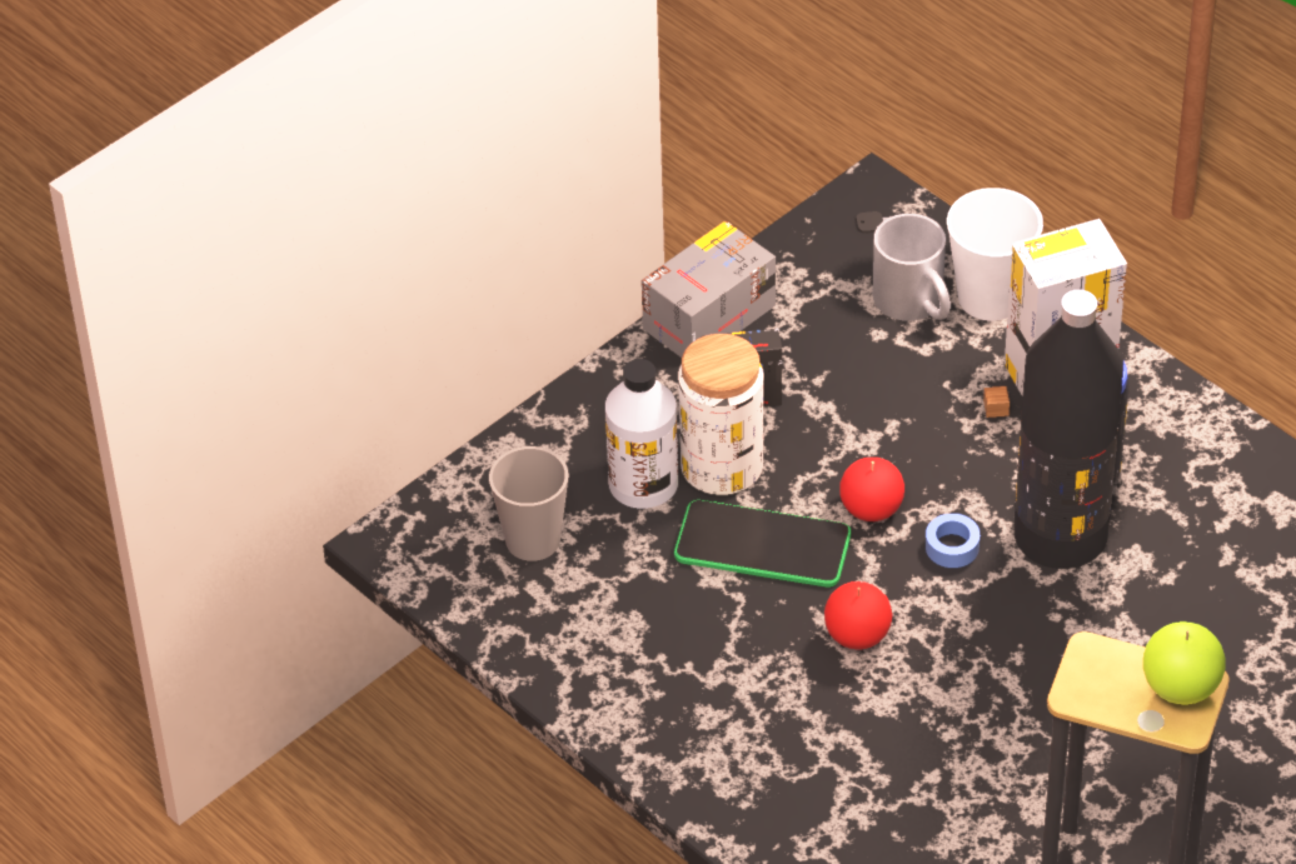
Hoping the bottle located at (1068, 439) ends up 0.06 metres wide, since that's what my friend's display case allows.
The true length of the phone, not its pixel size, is 0.16 metres.
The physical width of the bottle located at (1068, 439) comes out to 0.09 metres.
